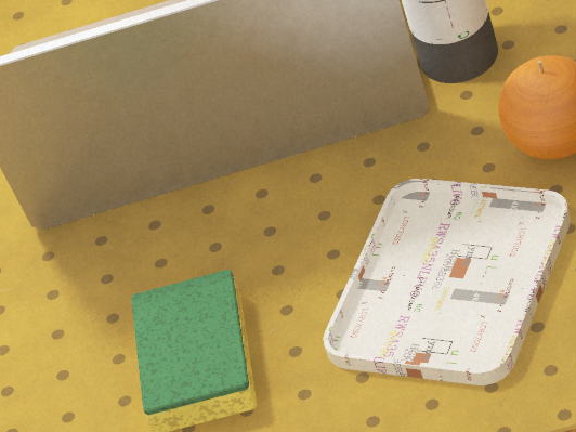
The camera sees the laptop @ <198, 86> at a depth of 1.93 m.
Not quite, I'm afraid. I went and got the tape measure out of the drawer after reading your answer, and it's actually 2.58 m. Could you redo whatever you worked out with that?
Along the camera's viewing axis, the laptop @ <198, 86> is 2.58 m out.
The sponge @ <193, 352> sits 2.49 m from the camera.
